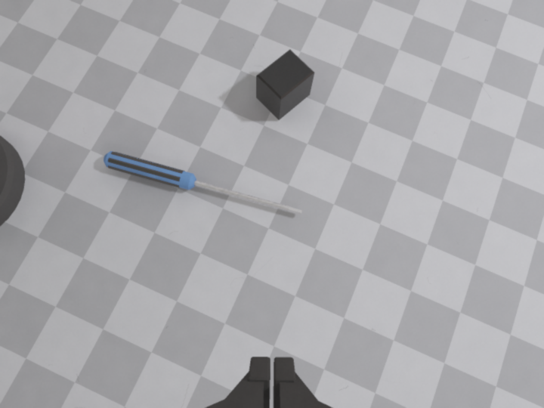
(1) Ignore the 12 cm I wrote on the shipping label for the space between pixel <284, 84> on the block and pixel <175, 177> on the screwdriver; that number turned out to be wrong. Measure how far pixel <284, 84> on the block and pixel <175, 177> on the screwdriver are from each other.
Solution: Approximately 10.4 cm
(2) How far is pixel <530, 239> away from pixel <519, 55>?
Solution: Approximately 16 cm
